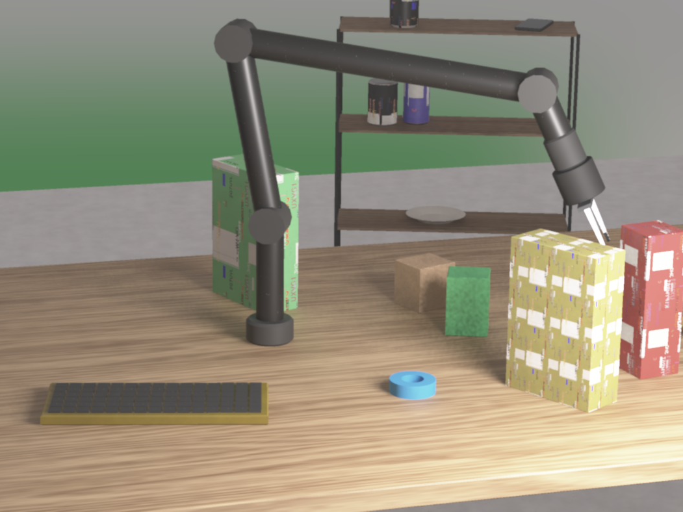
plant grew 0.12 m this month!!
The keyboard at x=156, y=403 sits 2.7 m from the camera.
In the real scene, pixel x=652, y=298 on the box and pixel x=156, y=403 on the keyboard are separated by 0.7 m, point to point.
